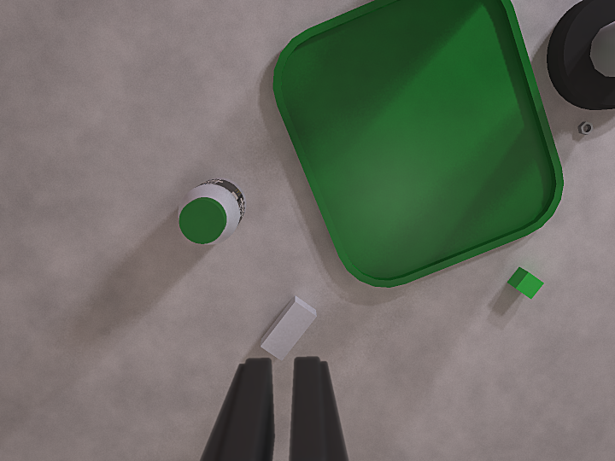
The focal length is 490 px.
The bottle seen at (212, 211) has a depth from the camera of 33 cm.
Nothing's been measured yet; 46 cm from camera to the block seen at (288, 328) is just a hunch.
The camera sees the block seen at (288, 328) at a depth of 42 cm.
